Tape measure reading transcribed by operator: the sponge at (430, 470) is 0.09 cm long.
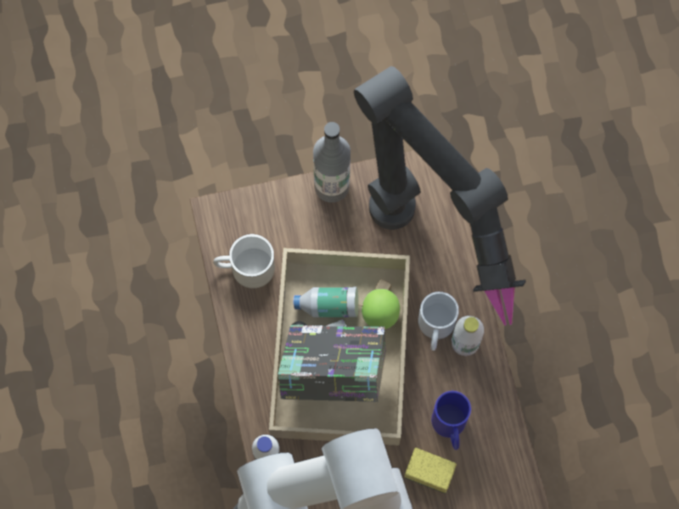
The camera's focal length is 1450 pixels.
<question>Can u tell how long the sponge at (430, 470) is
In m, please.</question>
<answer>0.09 cm can't be right. It looks like about 0.09 m.</answer>
